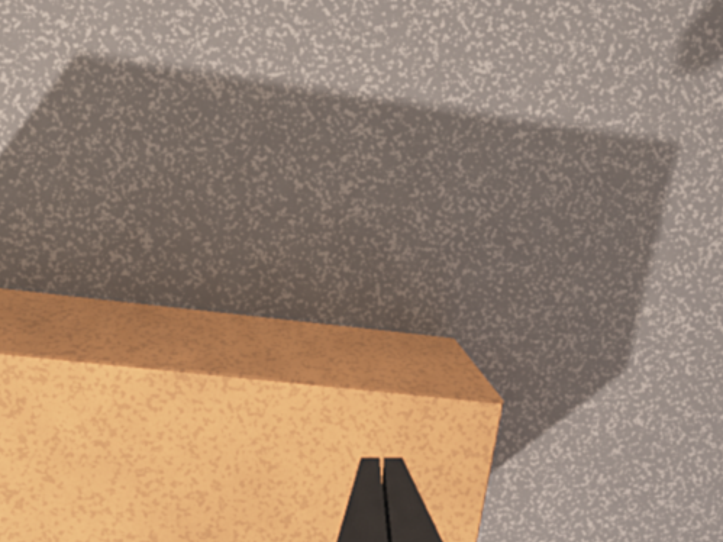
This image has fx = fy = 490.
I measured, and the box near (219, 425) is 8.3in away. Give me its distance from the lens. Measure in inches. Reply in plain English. I'll go with the given 8.3in.
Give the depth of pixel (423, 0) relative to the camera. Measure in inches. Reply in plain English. It's 10.7in away.
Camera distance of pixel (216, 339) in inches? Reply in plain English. The depth is 9.7in.
